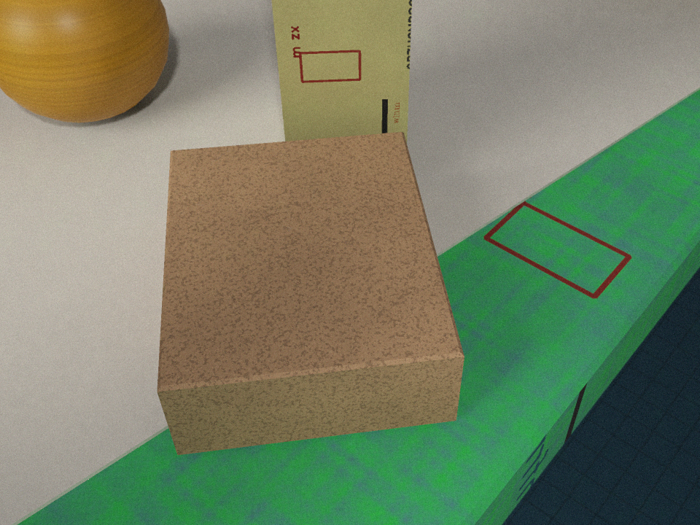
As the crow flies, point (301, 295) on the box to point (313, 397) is 24 millimeters.
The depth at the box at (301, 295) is 191 millimeters.
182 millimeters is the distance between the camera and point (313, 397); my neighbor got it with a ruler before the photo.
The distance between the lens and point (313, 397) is 182 millimeters.
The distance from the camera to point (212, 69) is 307 millimeters.
